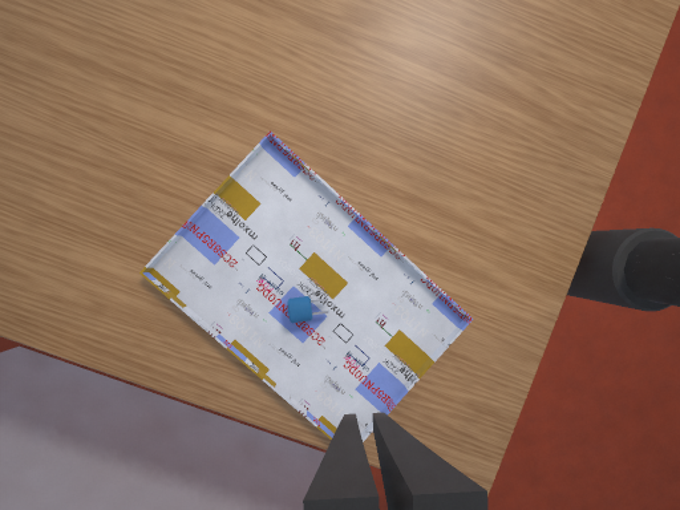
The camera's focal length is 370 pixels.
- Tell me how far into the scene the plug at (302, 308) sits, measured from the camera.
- Roughly 36.6 cm.
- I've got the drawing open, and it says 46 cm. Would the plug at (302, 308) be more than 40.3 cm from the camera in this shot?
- Yes.
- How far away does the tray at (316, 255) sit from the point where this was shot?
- Roughly 49 cm.
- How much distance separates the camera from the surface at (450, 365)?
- Roughly 50.8 cm.
